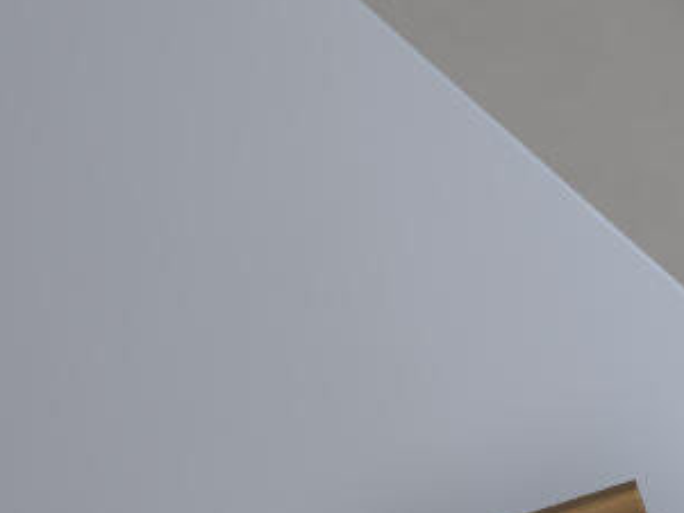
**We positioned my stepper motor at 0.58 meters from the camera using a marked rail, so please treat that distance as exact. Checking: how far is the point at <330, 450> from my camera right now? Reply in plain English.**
Its depth is about 0.427 meters.

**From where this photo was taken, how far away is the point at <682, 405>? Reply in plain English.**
Estimated at 0.401 meters.

